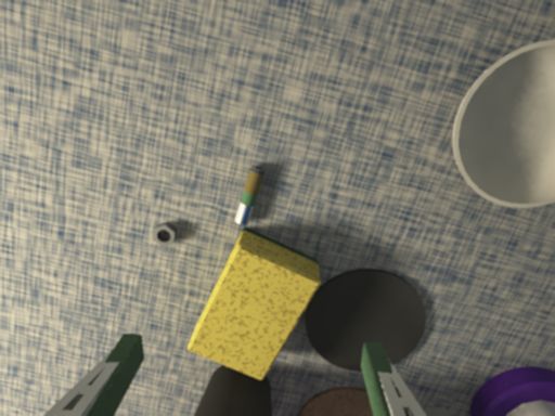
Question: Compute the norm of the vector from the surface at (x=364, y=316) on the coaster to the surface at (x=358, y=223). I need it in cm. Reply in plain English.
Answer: The surface at (x=364, y=316) on the coaster and the surface at (x=358, y=223) are 8.1 cm apart.

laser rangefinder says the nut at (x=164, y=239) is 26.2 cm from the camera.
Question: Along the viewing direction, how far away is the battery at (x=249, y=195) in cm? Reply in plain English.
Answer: The distance between the lens and the battery at (x=249, y=195) is 24.3 cm.

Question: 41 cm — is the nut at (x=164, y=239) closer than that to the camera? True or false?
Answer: True.

